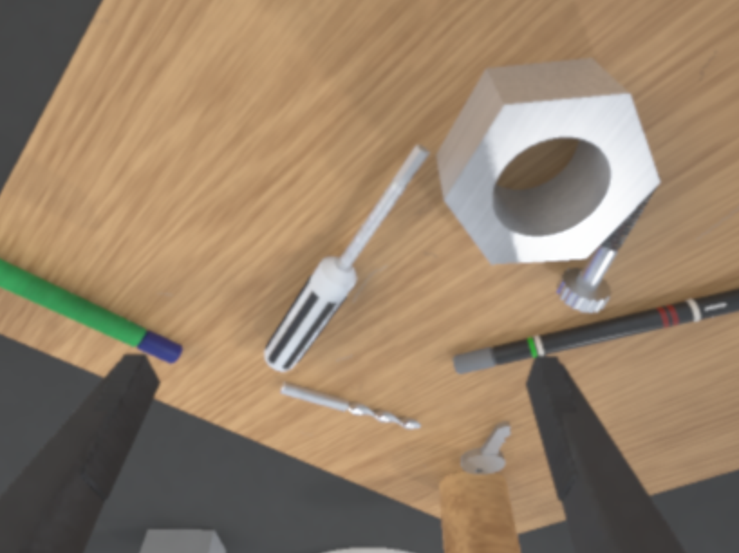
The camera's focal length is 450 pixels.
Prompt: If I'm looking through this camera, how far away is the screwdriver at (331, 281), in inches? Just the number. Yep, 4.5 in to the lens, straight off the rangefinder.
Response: 4.5

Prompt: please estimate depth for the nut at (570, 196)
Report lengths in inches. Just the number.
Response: 3.8

